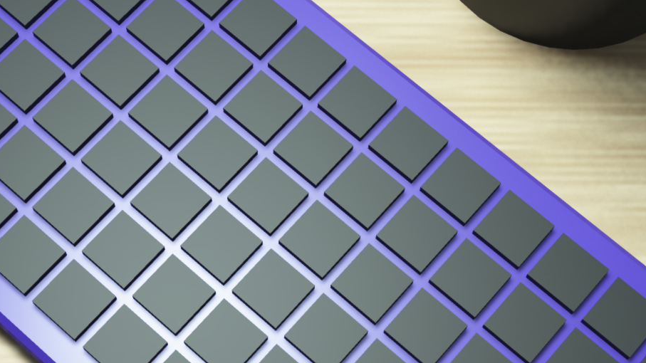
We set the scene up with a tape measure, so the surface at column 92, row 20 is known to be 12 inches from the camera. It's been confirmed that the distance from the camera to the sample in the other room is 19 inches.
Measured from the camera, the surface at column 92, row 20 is 12 inches away.
